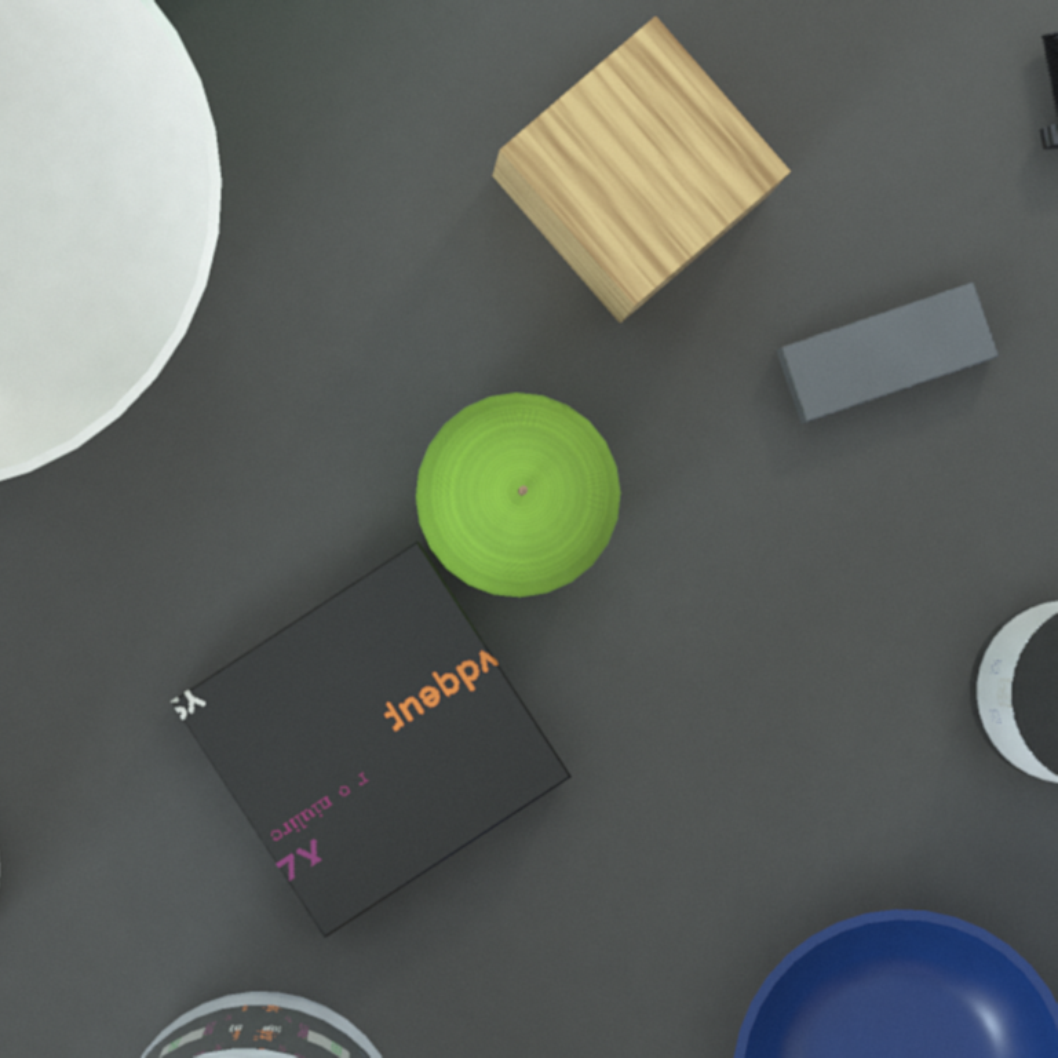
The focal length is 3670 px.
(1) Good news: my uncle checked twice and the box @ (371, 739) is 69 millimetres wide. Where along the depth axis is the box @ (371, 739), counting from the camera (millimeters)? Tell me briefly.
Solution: 863 millimetres from the camera.
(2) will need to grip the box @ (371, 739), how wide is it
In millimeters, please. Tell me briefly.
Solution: From what you told me, 69 millimetres.
